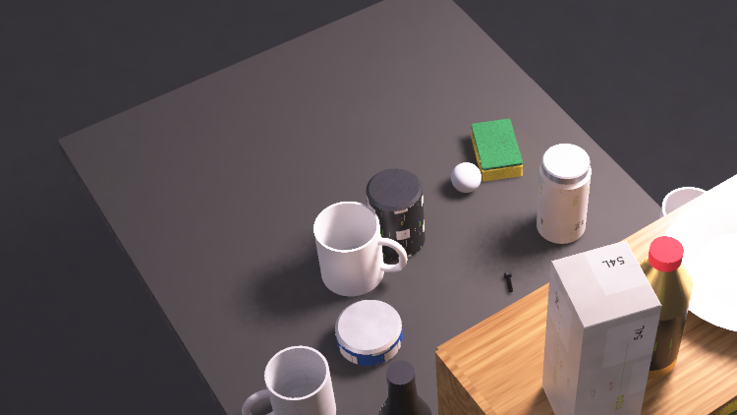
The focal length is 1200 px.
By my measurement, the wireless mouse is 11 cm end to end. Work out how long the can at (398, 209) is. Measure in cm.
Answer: roughly 10 cm
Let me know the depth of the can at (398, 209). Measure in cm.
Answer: roughly 156 cm
